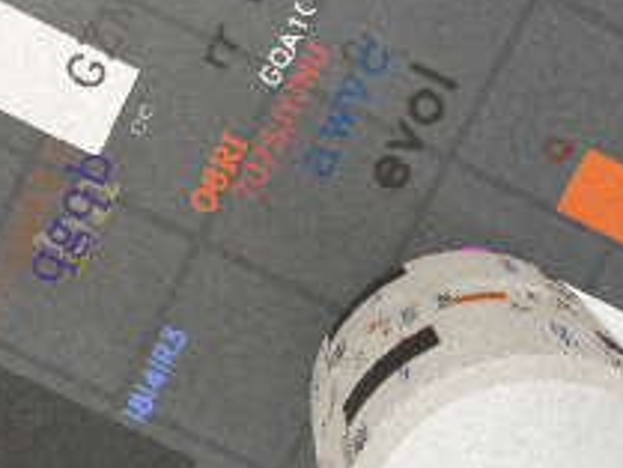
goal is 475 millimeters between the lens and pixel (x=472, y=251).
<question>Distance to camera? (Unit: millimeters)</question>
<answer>406 millimeters</answer>
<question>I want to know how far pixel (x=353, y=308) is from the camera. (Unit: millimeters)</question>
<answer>400 millimeters</answer>
